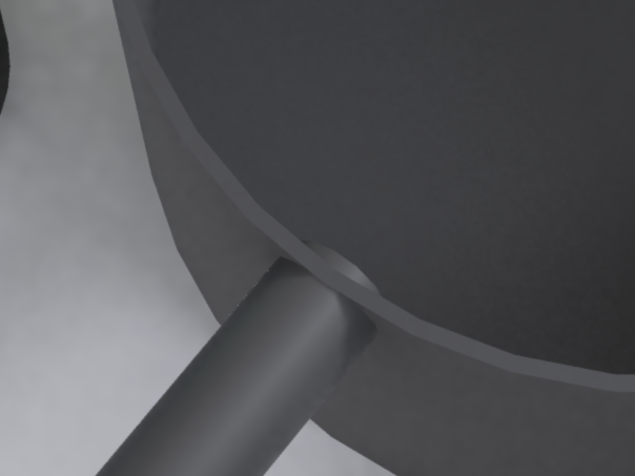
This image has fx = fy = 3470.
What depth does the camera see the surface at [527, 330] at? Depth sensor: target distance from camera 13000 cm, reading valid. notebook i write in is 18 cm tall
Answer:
It looks closer to 69.7 cm, so I'd double-check that 13000 cm.
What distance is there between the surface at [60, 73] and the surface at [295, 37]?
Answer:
Around 4.9 cm.
